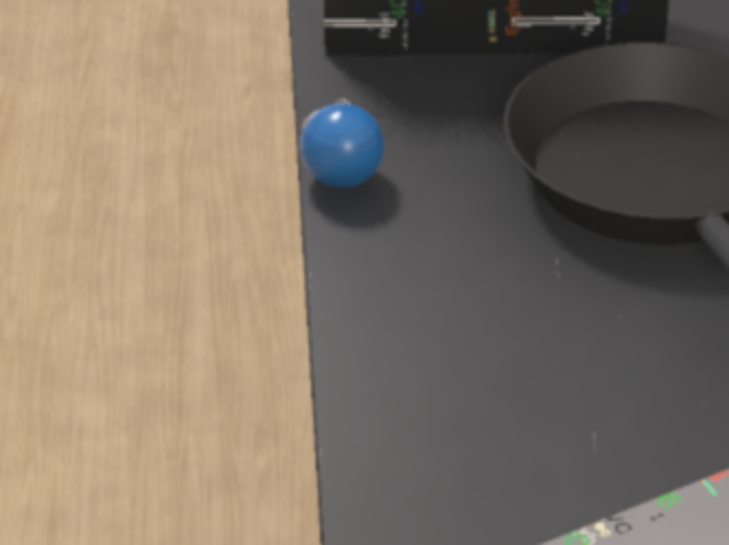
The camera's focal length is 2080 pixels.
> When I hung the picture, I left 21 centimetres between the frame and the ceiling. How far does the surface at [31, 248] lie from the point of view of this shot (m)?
2.89
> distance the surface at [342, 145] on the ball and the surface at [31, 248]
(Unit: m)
1.34
